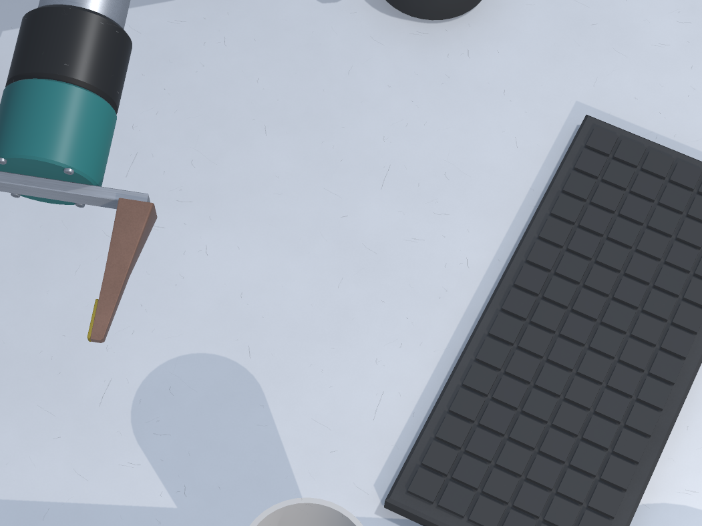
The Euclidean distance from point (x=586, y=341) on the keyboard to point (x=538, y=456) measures 8.2 centimeters.
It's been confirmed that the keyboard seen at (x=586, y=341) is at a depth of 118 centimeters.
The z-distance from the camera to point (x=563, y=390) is 116.5 centimeters.
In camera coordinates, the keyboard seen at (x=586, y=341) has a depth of 118 centimeters.
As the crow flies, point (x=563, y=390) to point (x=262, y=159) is 26.4 centimeters.
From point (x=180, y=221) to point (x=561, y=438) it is 29.3 centimeters.
